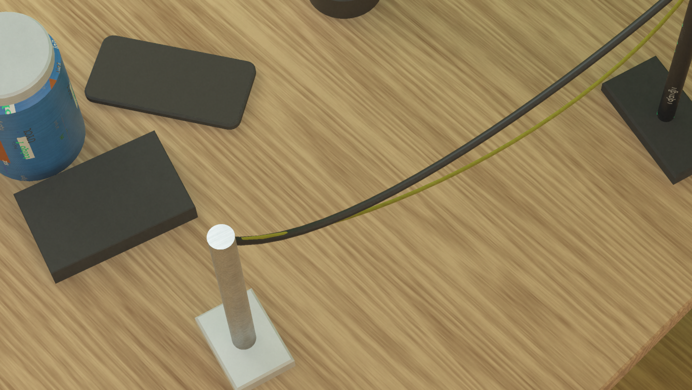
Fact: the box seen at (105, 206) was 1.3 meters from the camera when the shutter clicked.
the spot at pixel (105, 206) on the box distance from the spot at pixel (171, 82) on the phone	0.14 meters
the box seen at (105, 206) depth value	1.3 meters
